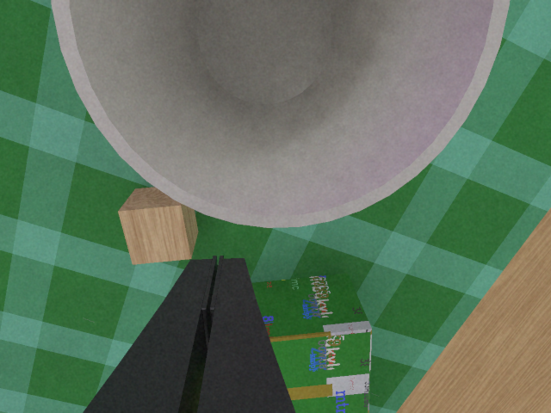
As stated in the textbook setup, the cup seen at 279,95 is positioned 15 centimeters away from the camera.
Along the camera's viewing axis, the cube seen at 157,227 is 14.7 centimeters out.
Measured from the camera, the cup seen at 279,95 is 15 centimeters away.
